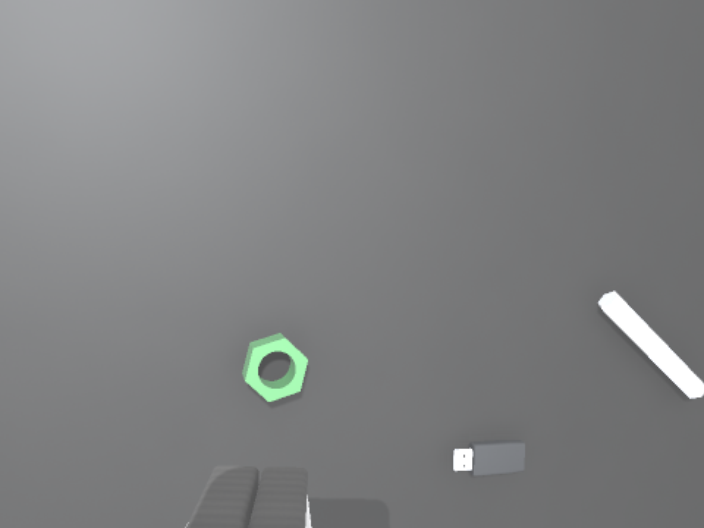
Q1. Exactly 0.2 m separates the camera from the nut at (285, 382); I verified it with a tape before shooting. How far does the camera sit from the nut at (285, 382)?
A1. 0.2 m

